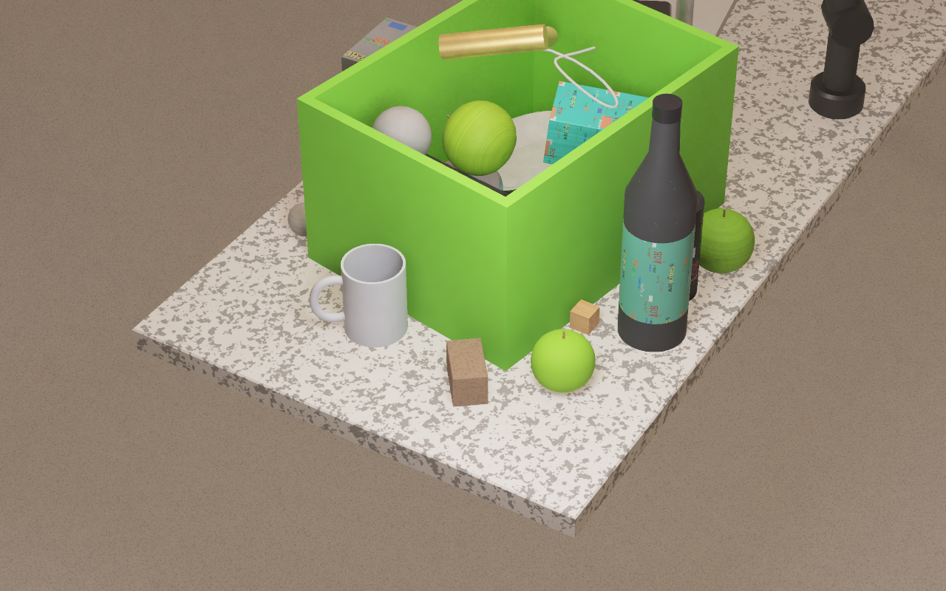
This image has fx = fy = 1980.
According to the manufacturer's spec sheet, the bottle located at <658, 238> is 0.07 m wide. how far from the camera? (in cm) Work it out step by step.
Physical span ~ 7.0 cm (as stated)
Edge pixels: (623, 220), (695, 225)
Apparent span = sqrt((695 - 623)**2 + (225 - 220)**2) = 72 px
Depth = focal length * physical span / apparent span = 1980 * 7.0 / 72 = 192.5 cm
